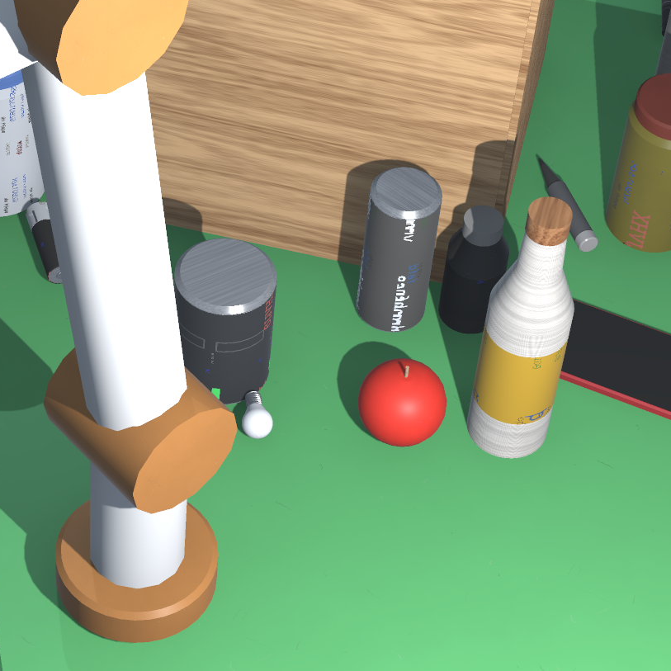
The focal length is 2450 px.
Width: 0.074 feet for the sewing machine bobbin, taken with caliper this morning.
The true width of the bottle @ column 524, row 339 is 0.2 feet.
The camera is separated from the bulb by 5.9 feet.
